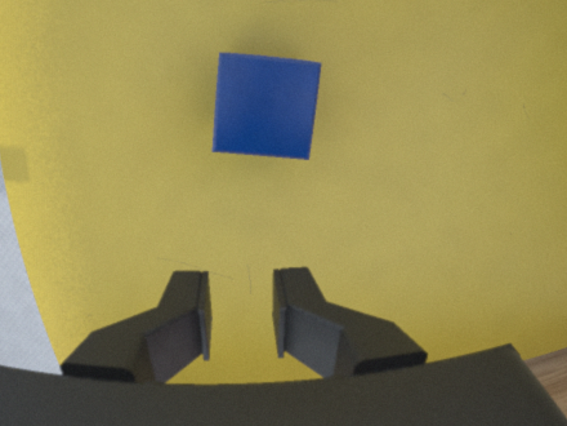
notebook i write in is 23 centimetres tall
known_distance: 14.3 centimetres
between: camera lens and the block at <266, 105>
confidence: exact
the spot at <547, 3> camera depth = 16.9 centimetres
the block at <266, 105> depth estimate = 14.3 centimetres
